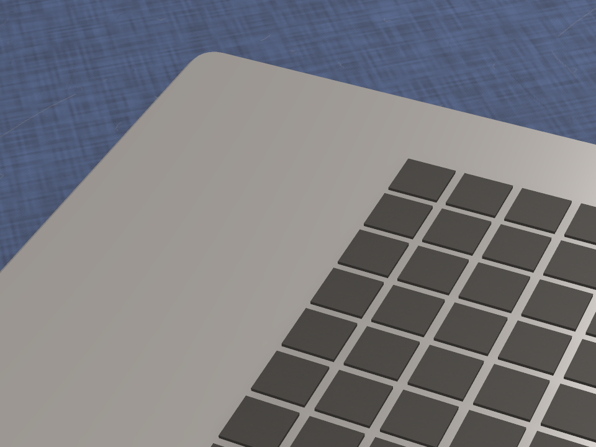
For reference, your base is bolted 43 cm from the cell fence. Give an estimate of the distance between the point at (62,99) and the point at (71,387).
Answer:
Approximately 15.4 cm
